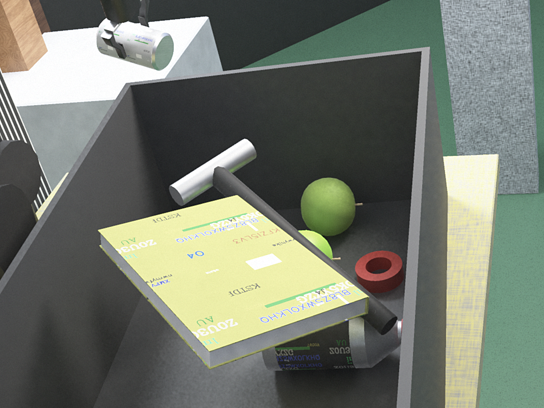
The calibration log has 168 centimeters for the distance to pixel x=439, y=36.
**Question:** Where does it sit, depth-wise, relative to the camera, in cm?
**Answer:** 168 cm.

